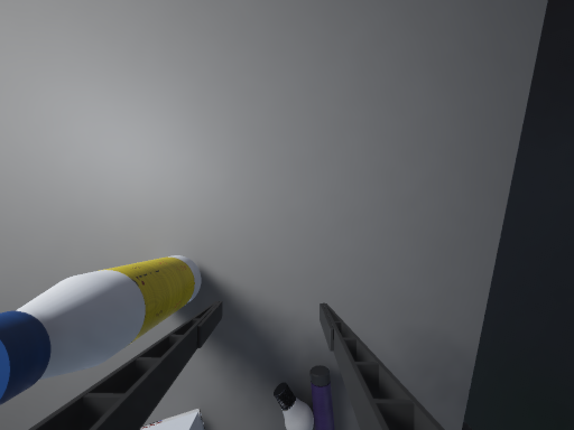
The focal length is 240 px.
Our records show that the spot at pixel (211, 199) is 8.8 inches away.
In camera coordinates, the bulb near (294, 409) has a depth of 7.5 inches.
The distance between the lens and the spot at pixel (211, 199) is 8.8 inches.
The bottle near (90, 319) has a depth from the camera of 4.1 inches.
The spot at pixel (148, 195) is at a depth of 8.8 inches.
